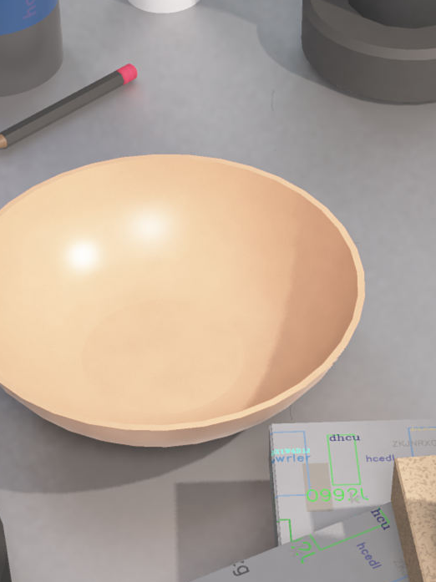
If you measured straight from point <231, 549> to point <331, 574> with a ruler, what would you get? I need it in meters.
0.09 metres
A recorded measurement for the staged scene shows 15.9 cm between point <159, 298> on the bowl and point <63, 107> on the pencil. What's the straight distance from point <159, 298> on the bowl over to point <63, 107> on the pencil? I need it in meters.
0.159 metres
